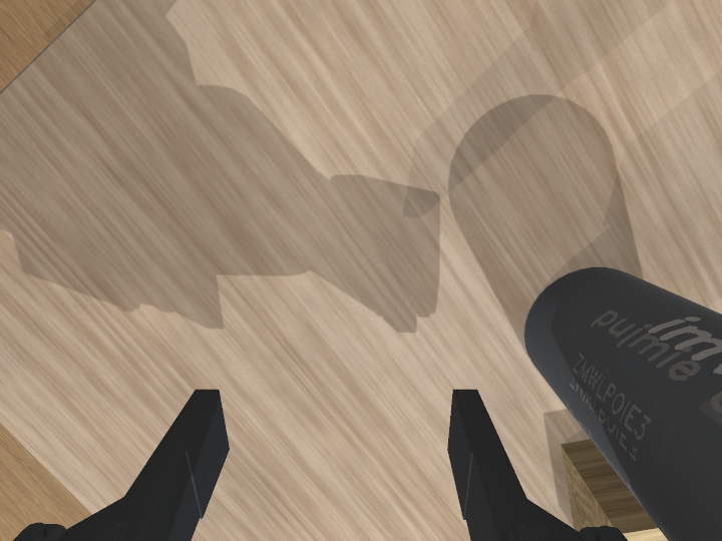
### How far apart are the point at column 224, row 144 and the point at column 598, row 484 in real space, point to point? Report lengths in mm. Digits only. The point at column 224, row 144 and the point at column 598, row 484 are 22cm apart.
220

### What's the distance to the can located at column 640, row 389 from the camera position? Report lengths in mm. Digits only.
112

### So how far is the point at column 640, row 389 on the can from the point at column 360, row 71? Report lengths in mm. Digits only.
149

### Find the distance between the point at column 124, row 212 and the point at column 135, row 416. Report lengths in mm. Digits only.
106

